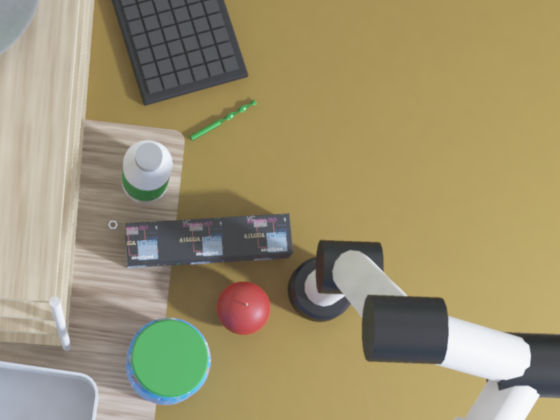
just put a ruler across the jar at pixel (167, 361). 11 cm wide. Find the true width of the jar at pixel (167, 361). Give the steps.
Actual span = 11.0 cm (from the question)
There's nothing to calculate: the width is 11.0 cm.
